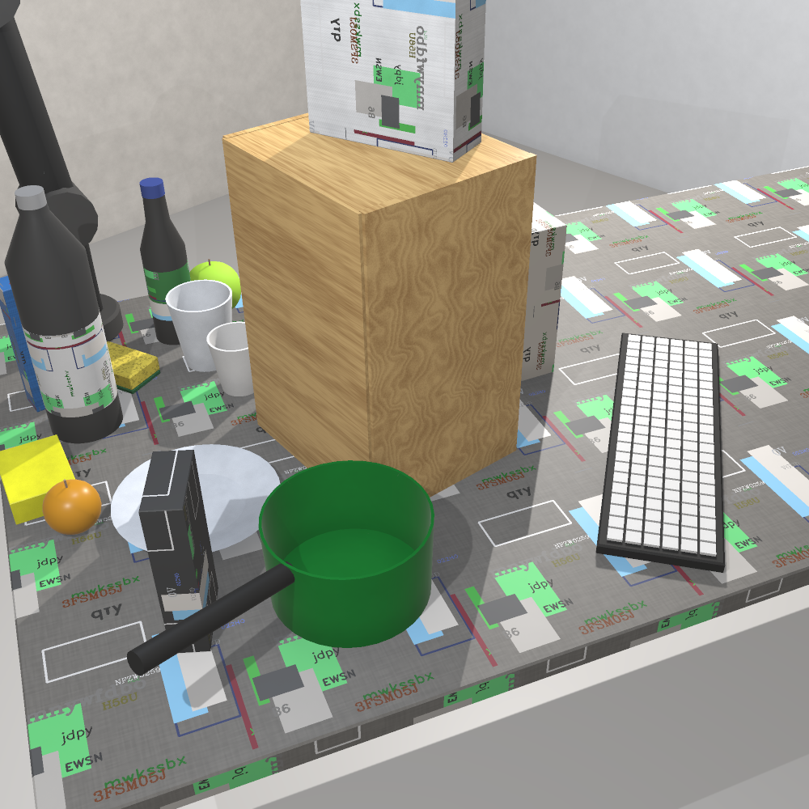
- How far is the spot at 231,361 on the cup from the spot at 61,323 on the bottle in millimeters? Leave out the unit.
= 217
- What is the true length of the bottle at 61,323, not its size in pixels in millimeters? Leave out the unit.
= 316
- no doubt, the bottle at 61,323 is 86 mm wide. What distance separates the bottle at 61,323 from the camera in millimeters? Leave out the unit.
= 1106
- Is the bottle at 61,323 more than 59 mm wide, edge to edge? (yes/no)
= Yes.
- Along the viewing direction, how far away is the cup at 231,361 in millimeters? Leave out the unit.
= 1237
